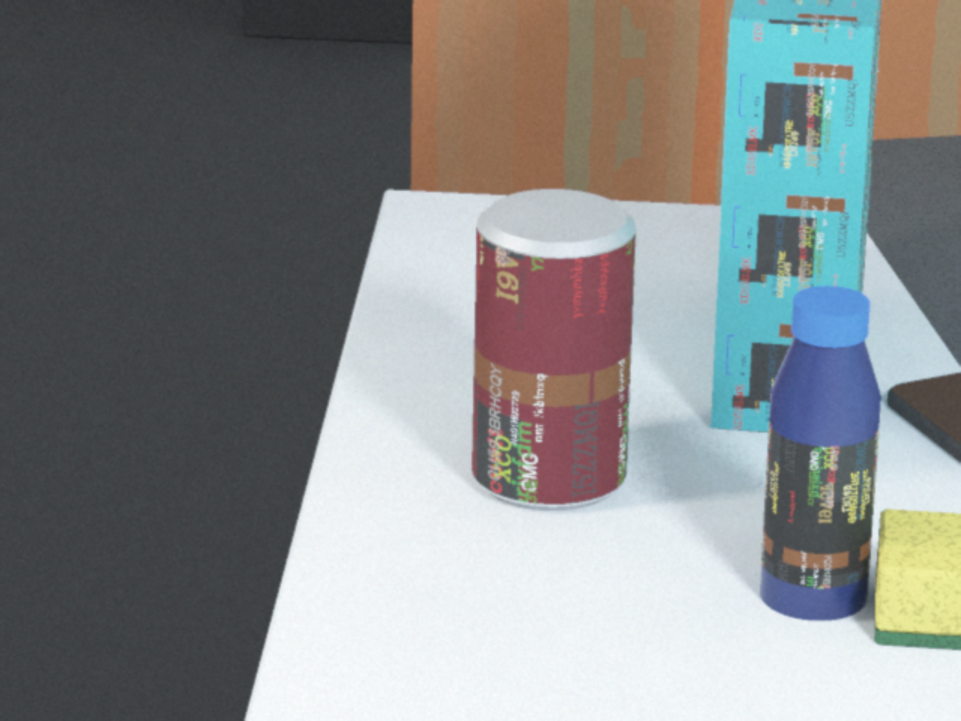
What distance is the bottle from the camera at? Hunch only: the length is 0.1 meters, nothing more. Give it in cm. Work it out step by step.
Real span ≈ 13.5 cm
Endpoints: (811, 621), (832, 286)
Apparent span = √((832 − 811)² + (621 − 286)²) = 336 px
Focal length ≈ 3910 px
Distance = focal length × real span ÷ apparent span = 3910 × 13.5 ÷ 336 = 157.1 cm
